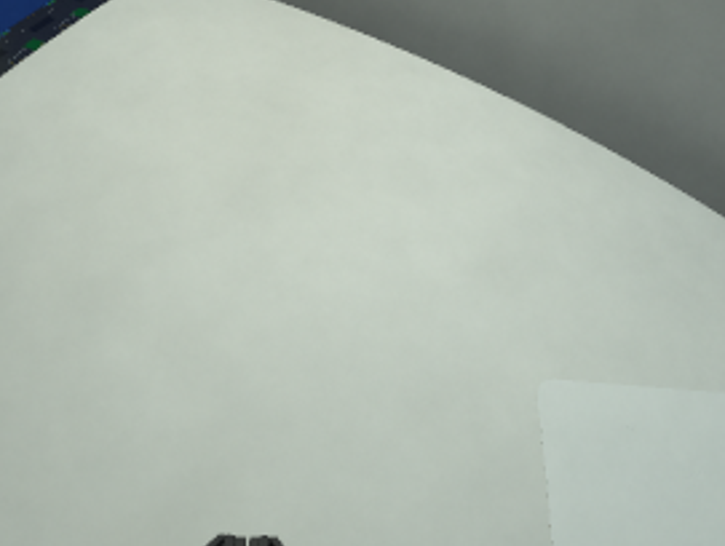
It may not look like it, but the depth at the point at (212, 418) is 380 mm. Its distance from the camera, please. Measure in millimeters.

380 mm.

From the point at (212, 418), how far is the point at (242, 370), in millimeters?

38 mm.

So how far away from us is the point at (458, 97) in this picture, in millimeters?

613 mm.

